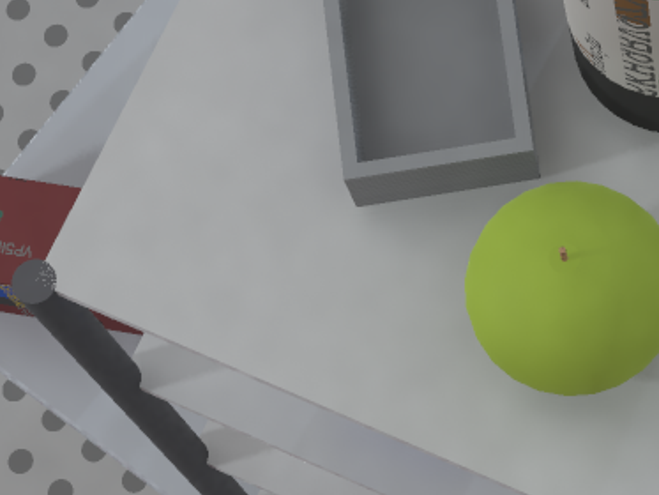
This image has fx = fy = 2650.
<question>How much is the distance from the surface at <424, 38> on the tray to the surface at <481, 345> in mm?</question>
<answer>I'd say 133 mm.</answer>
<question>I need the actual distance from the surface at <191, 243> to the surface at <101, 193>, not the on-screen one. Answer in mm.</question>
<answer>Somewhere around 45 mm.</answer>
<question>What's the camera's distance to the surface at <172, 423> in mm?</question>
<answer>1288 mm, roughly.</answer>
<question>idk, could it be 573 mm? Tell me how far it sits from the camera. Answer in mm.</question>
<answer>That's 1288 mm.</answer>
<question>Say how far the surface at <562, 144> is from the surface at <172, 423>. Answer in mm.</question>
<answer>I'd say 307 mm.</answer>
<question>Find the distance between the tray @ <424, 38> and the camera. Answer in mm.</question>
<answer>I'd estimate 1086 mm.</answer>
